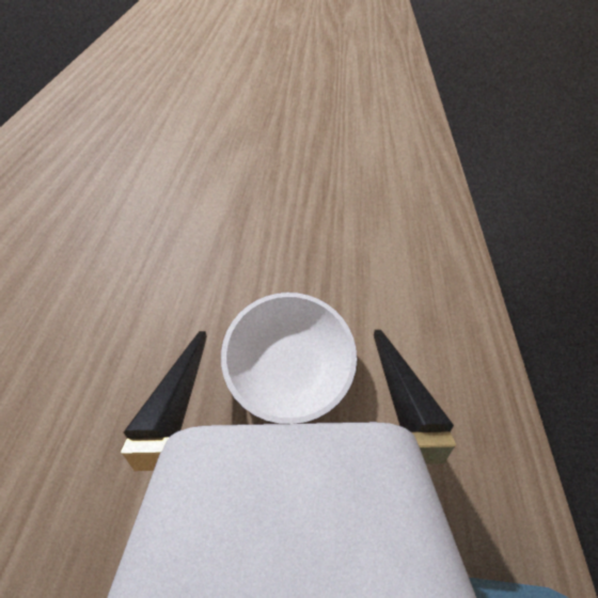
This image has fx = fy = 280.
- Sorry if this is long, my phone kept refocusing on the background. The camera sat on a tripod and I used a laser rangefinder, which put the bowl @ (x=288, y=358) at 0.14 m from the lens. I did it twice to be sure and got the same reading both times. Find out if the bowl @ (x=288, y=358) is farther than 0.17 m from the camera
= no
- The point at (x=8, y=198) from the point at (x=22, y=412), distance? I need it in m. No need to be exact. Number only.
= 0.15
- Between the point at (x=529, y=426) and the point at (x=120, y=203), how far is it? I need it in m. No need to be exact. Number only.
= 0.27
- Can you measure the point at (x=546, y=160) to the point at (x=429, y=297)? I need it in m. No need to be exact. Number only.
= 1.34
